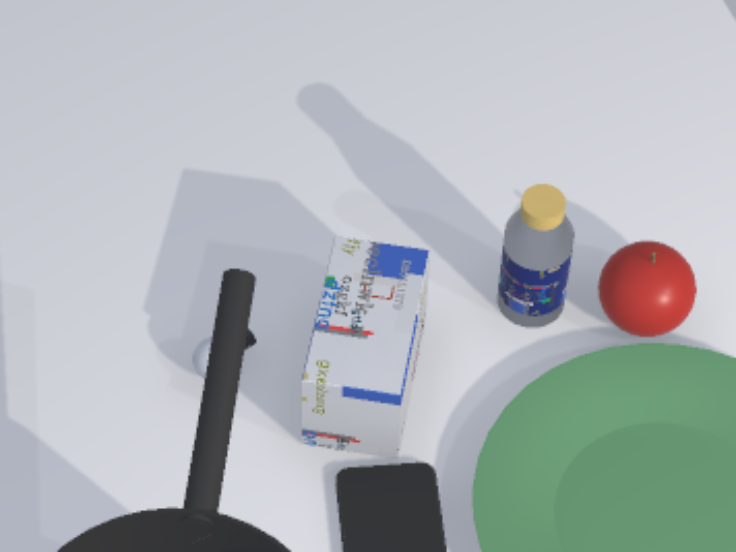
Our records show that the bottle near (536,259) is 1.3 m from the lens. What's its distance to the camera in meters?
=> 1.3
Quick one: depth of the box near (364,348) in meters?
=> 1.26
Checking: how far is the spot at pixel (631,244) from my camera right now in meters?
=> 1.34
